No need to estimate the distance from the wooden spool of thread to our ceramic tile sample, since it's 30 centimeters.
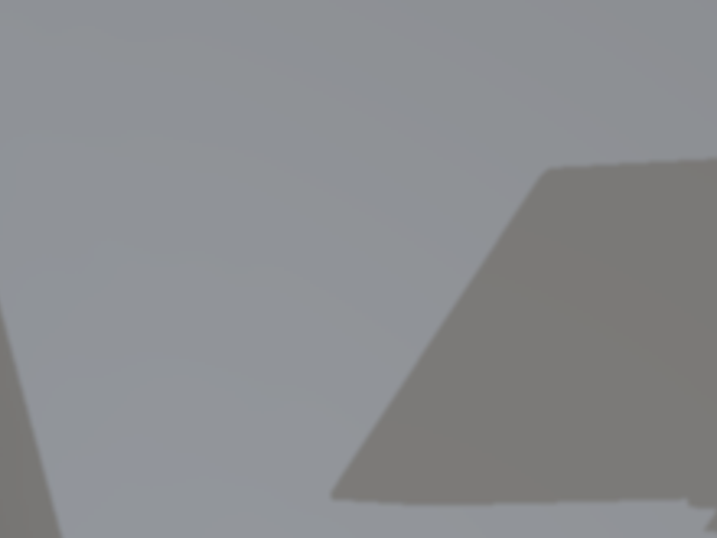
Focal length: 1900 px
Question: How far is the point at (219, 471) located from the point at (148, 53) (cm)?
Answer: 4.4 centimeters.

